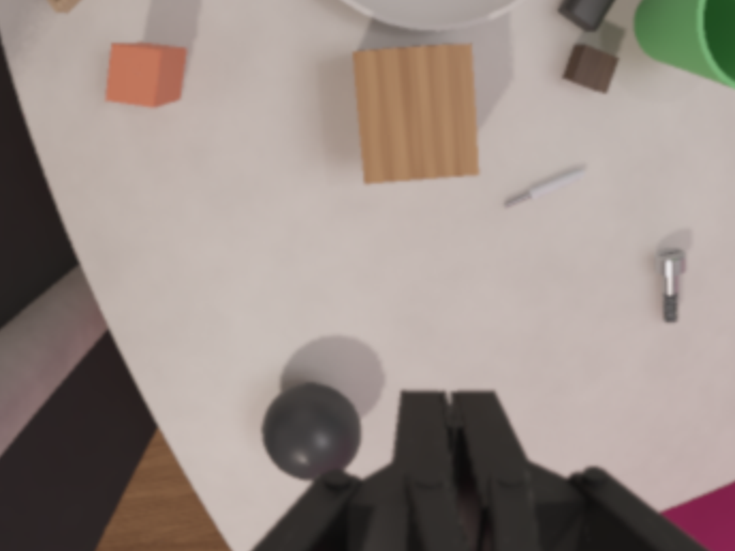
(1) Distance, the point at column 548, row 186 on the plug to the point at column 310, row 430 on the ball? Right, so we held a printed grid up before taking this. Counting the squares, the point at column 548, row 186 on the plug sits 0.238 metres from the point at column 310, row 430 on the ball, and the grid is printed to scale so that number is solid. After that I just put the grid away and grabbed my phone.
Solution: 0.238 metres
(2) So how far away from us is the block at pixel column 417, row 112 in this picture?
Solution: Approx. 0.344 metres
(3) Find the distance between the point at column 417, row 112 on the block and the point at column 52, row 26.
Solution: Approx. 0.281 metres
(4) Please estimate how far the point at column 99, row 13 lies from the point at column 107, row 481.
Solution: Approx. 0.723 metres
